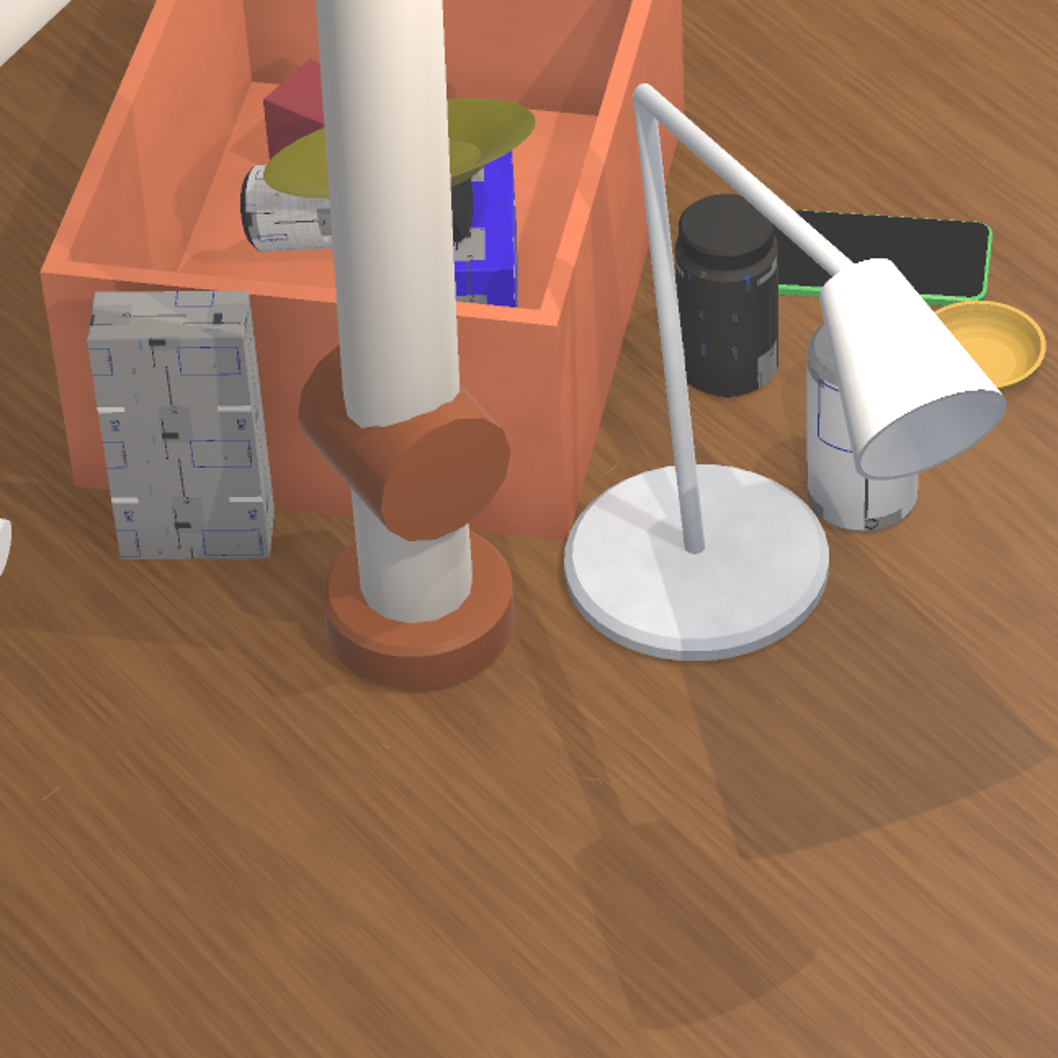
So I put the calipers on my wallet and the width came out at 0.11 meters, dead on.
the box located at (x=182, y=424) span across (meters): 0.09
